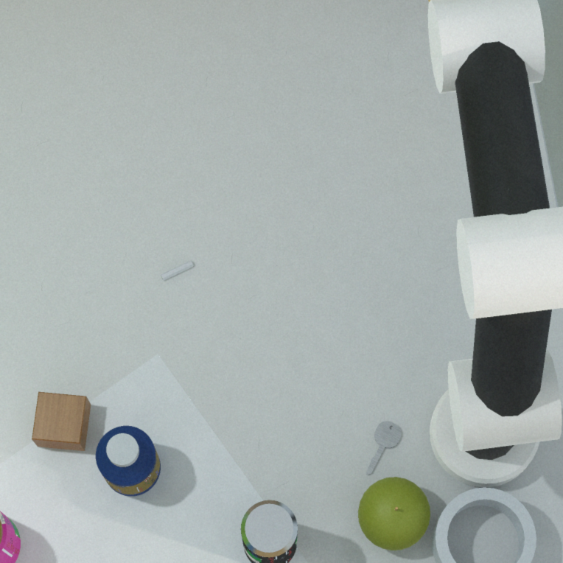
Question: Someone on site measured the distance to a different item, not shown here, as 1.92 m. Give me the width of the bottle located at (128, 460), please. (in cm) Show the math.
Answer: Distance from the camera ≈ 179.5 cm
Opposite edges: (102, 474), (154, 448)
Span in pixels = √((154 − 102)² + (474 − 448)²) = 58 px
Focal length ≈ 1870 px
True span = distance from the camera × span in pixels ÷ focal length = 179.5 × 58 ÷ 1870 = 5.6 cm
